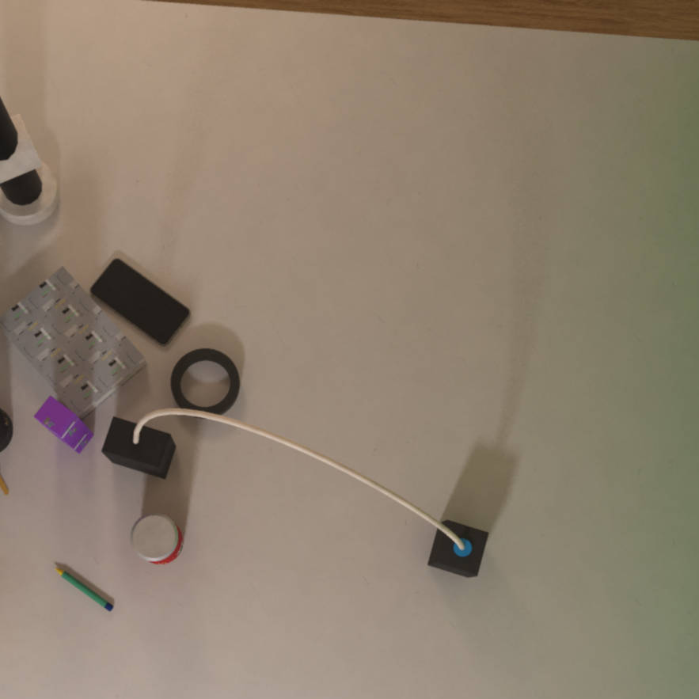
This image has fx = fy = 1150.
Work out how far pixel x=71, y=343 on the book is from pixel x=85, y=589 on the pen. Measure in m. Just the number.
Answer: 0.36
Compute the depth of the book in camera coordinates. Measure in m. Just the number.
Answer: 1.72
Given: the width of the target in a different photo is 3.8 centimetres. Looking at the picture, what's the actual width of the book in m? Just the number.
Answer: 0.13
